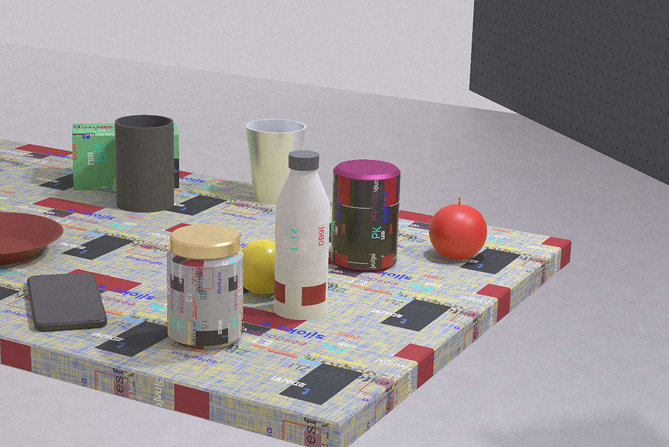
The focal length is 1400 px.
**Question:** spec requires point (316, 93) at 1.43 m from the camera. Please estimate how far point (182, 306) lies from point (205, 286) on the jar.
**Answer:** Roughly 0.03 m

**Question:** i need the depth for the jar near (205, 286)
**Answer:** Roughly 1.28 m

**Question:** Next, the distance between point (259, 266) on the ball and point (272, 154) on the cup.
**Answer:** Roughly 0.34 m

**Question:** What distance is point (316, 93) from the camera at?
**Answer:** Roughly 6.4 m

